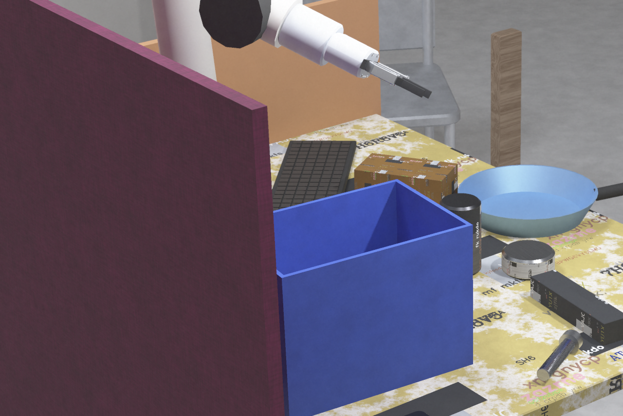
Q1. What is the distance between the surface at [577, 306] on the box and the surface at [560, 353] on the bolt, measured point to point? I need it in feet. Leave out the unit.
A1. 0.4

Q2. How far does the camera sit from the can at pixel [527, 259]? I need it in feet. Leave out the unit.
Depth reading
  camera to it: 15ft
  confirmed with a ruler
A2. 15

